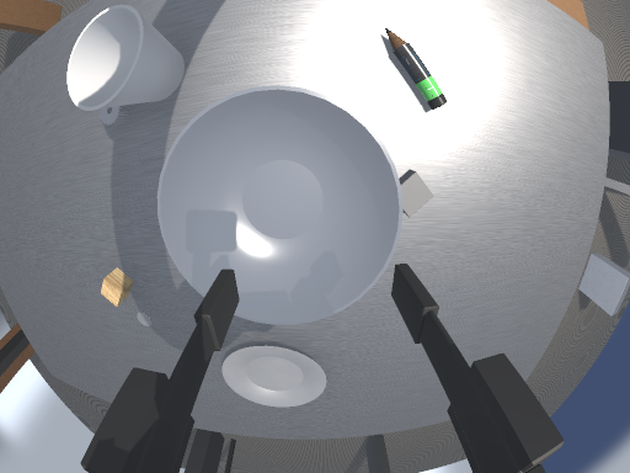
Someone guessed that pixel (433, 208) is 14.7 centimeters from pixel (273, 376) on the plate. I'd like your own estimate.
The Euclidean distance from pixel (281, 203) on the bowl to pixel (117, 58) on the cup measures 22.5 centimeters.
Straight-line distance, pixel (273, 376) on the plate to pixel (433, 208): 30.9 centimeters.
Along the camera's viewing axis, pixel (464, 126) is 21.7 centimeters out.
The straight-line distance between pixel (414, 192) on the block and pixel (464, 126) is 9.5 centimeters.
